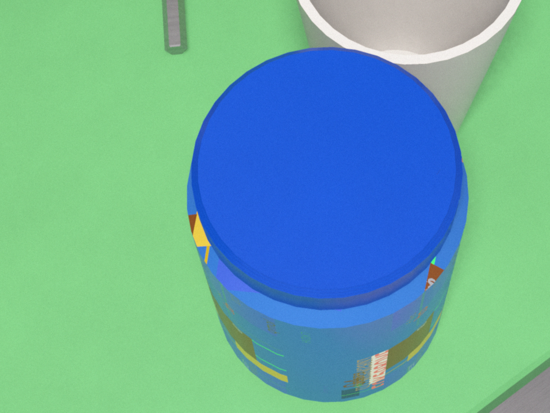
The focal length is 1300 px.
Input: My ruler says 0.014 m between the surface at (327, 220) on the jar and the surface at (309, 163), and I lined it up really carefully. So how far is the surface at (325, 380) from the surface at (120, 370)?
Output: approx. 0.068 m
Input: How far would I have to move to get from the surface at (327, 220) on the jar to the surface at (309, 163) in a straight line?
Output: 0.014 m
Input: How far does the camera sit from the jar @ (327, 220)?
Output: approx. 0.285 m
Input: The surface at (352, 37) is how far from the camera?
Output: approx. 0.391 m
